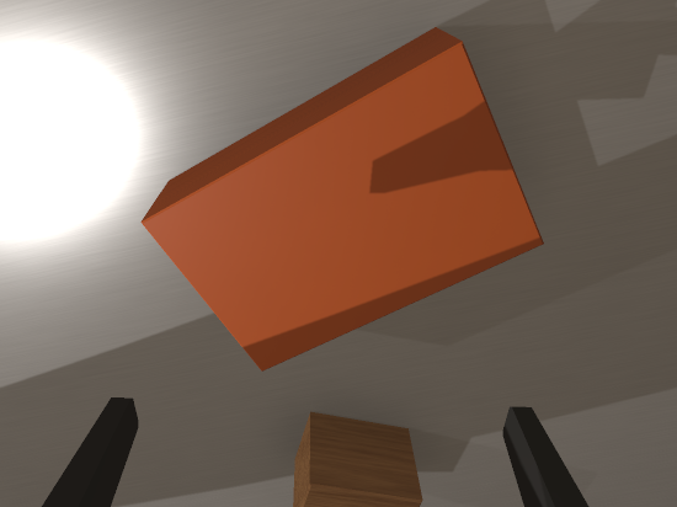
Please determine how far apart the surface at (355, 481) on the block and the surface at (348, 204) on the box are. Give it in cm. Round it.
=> Around 17 centimetres.
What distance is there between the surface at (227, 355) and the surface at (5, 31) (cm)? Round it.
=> Around 20 centimetres.
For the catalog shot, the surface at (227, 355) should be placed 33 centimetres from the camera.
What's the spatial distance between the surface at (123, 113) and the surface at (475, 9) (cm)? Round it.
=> Around 17 centimetres.
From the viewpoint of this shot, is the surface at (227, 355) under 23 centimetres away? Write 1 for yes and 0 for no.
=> 0
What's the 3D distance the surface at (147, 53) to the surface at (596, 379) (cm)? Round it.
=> Around 32 centimetres.
